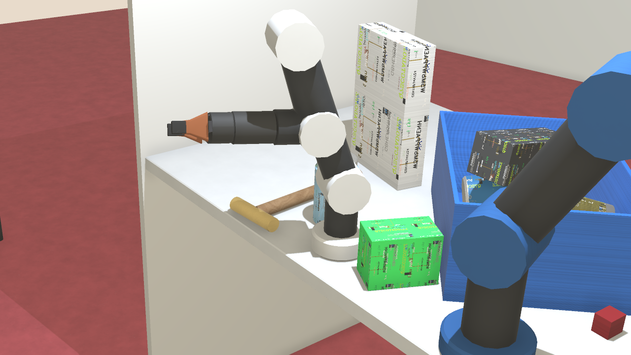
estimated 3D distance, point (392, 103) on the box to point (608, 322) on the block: 60.4cm
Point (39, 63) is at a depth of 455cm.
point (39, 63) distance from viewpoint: 455cm
